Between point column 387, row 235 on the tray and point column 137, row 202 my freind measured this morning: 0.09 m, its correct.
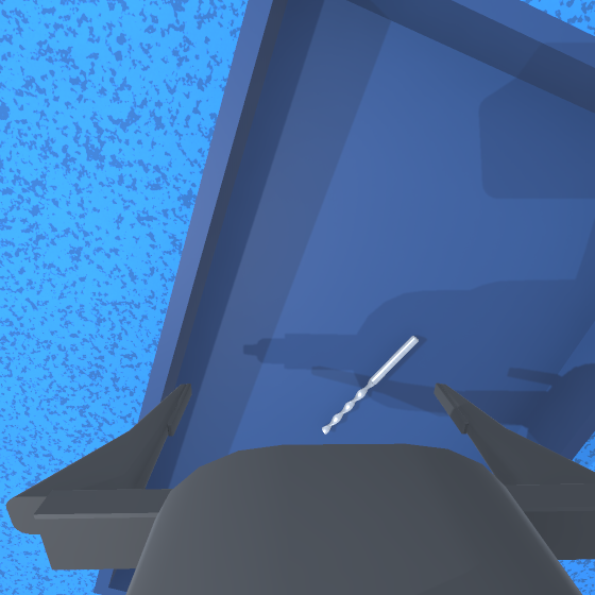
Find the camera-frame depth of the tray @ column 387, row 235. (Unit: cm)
About 11.9 cm.

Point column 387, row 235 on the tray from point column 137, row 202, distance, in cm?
9 cm.

